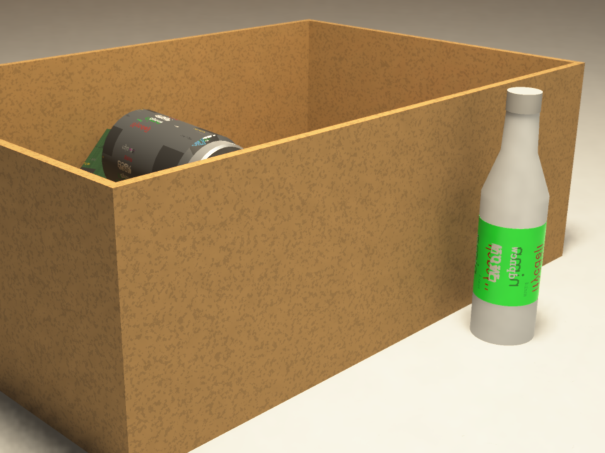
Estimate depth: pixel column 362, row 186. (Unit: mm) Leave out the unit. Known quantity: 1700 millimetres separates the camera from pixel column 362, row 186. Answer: 1700
